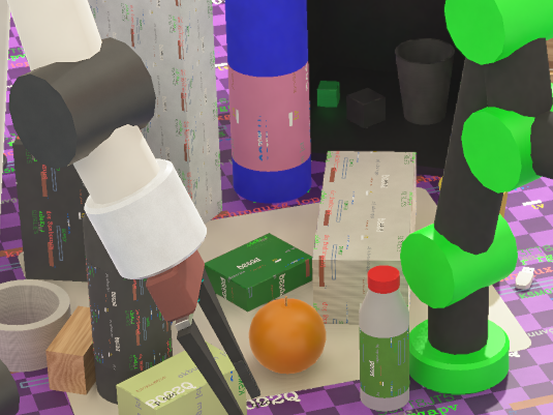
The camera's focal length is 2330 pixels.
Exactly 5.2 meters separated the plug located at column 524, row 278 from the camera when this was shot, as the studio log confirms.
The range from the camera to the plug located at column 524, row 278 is 5.2 meters.
